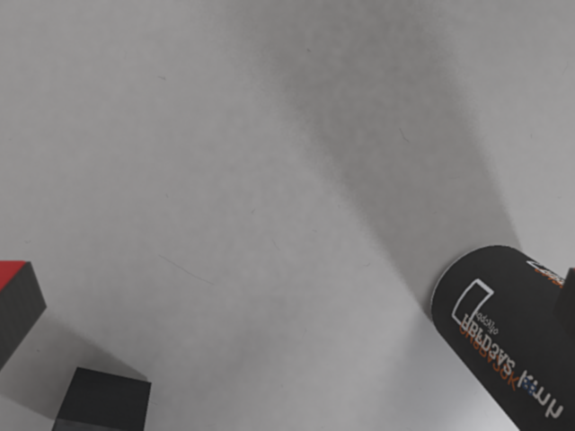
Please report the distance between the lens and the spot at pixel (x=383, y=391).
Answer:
approx. 27.1 cm
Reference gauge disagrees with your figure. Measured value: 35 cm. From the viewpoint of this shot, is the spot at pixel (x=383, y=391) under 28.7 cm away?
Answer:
no
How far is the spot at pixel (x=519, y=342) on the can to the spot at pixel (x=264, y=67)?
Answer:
approx. 20.6 cm
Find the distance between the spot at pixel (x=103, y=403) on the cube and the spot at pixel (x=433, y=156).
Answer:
approx. 25.6 cm
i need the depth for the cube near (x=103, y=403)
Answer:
approx. 27.7 cm
